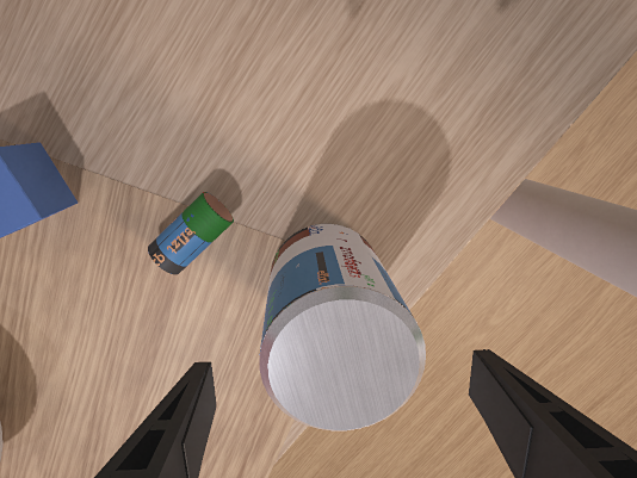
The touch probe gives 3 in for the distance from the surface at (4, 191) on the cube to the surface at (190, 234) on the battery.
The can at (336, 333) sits 5.3 in from the camera.
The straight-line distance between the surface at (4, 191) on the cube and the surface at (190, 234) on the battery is 3 in.
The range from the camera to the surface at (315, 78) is 7.5 in.
